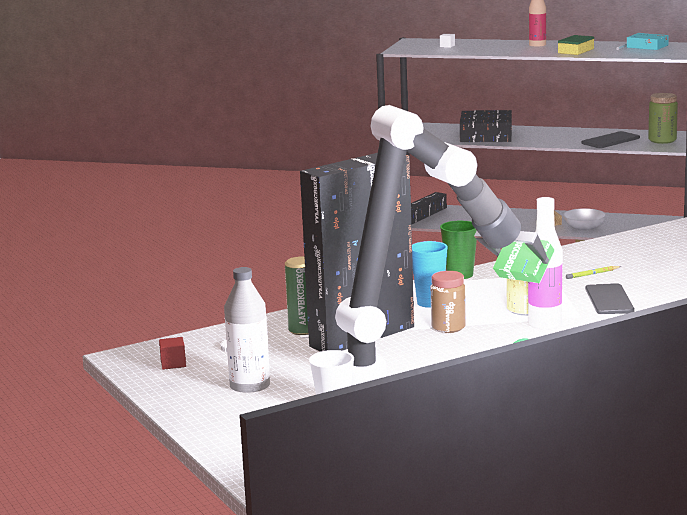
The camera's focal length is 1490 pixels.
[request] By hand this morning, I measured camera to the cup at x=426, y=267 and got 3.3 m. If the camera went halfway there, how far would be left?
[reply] That comes to 1.65 m.
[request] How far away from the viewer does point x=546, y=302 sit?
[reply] In camera coordinates, point x=546, y=302 has a depth of 3.17 m.
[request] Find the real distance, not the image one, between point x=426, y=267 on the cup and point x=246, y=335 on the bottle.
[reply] The straight-line distance between point x=426, y=267 on the cup and point x=246, y=335 on the bottle is 0.56 m.
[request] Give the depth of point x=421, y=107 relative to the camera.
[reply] Measured from the camera, point x=421, y=107 is 7.53 m away.
